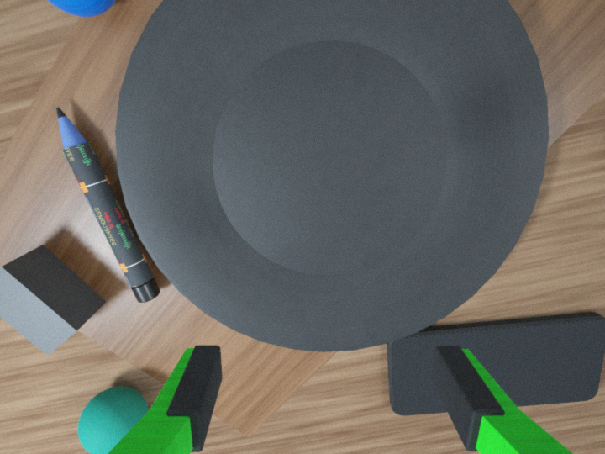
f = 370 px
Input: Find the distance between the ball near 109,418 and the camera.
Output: About 23.2 centimetres.
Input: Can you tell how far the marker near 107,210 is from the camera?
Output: About 21 centimetres.
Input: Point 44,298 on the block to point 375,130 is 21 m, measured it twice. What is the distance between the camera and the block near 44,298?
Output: About 20.9 centimetres.
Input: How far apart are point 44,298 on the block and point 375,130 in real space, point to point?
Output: 21 m can't be right. It looks like about 21 centimetres.
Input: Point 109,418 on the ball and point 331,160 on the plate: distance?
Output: About 21.2 centimetres.
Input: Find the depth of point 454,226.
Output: About 21.6 centimetres.
